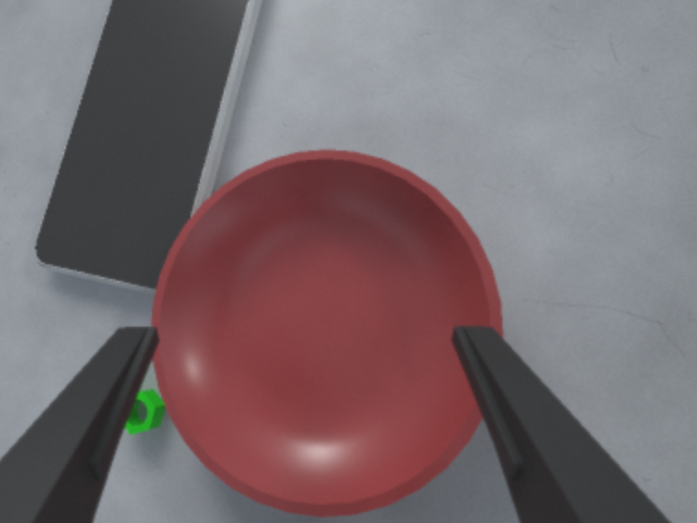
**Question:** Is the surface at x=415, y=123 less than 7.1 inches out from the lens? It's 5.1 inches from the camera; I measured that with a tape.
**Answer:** yes

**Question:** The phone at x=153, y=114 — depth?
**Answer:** ~5.4 inches

